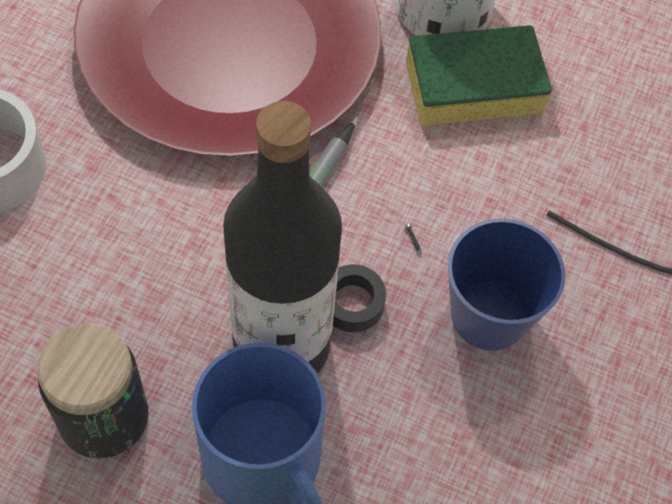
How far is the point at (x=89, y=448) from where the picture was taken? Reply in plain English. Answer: That's 825 millimetres.
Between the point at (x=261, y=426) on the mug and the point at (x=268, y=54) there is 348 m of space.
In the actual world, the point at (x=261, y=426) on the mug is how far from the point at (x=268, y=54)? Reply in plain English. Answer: 348 m can't be right. It looks like about 348 millimetres.
